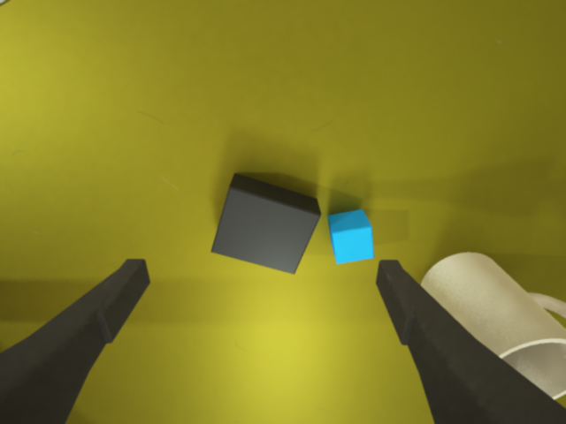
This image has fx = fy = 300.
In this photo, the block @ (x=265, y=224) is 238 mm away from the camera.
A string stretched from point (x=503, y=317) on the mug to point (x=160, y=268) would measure 292 mm.
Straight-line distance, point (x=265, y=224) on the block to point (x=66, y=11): 196 mm.
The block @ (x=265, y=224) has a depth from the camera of 238 mm.
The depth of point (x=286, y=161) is 248 mm.
